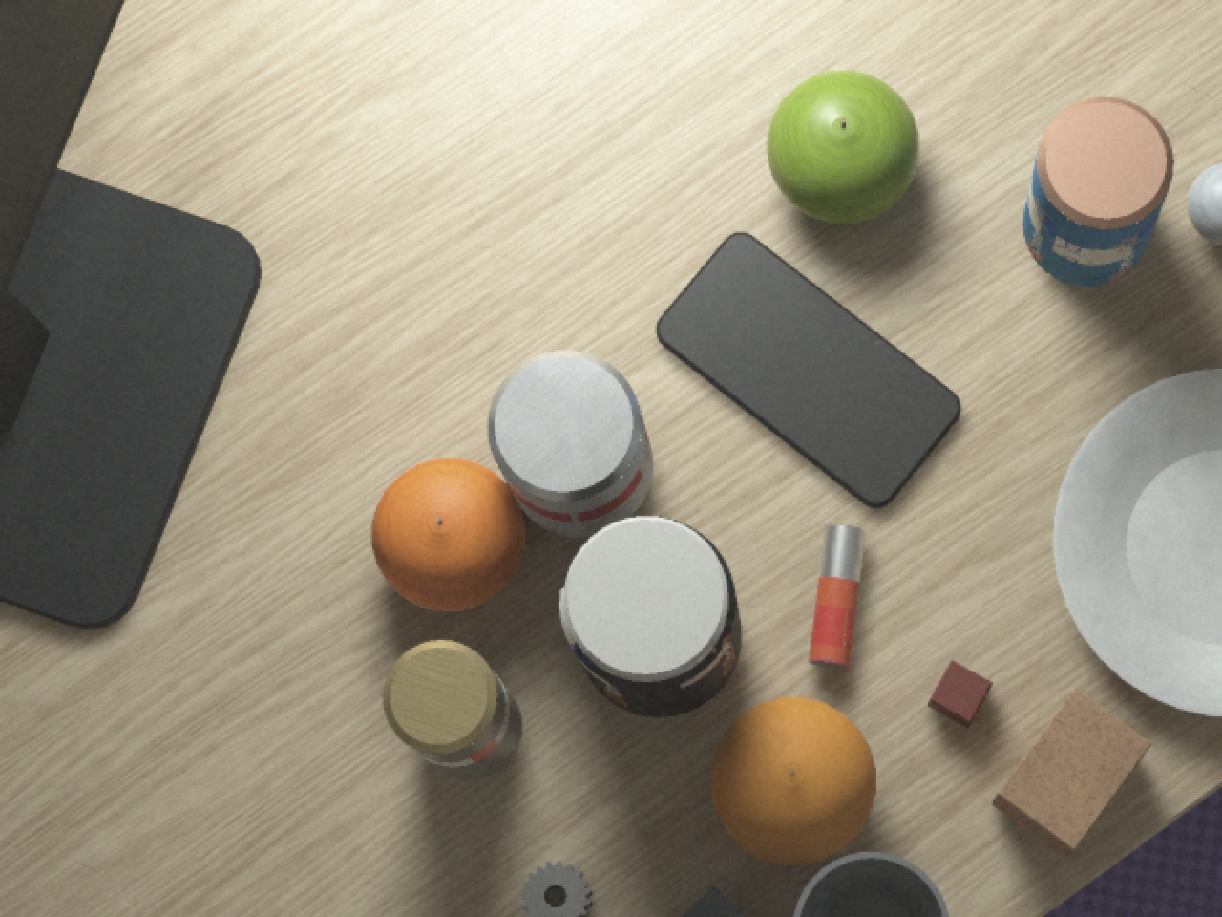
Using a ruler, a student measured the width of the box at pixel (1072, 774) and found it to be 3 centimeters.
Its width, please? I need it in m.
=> 0.03 metres
